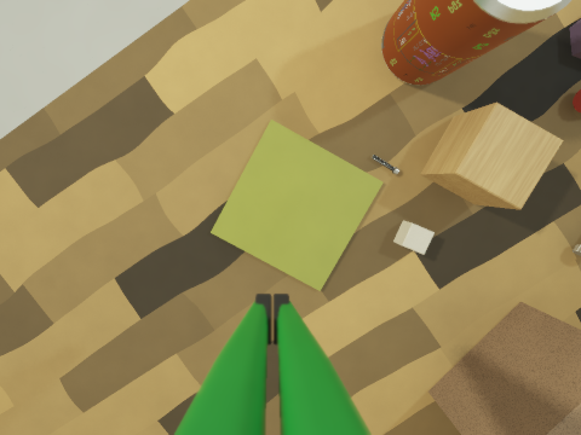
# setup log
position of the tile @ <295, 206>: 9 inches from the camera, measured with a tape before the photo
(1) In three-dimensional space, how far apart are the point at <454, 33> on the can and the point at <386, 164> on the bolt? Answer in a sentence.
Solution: Measured point to point, the point at <454, 33> on the can and the point at <386, 164> on the bolt are 3.4 inches apart.
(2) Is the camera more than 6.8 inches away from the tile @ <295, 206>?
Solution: Yes
